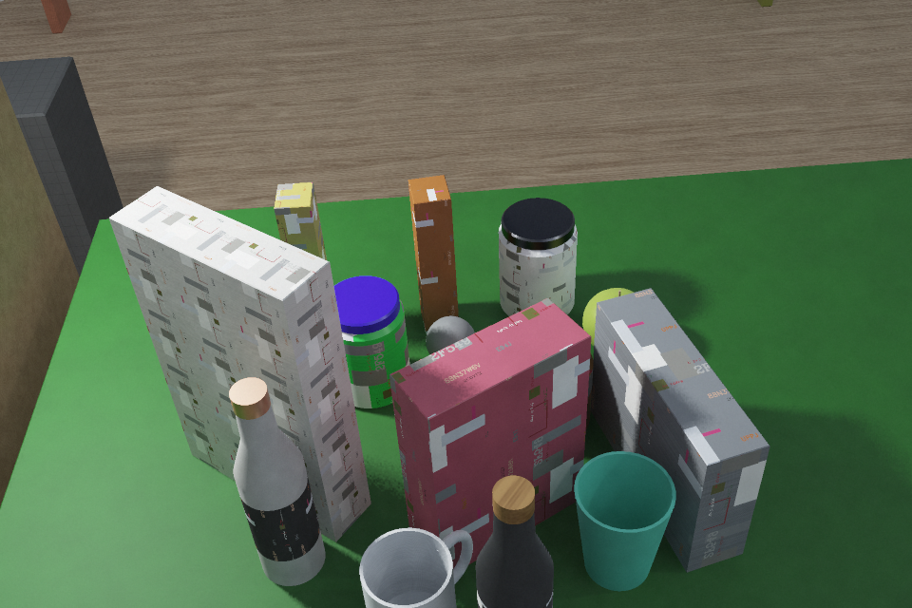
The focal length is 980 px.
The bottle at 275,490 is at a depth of 81.8 cm.
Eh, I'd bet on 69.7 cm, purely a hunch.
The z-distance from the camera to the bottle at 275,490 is 81.8 cm.
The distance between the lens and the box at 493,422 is 81 cm.
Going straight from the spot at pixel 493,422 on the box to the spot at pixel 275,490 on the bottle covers 19.1 cm.
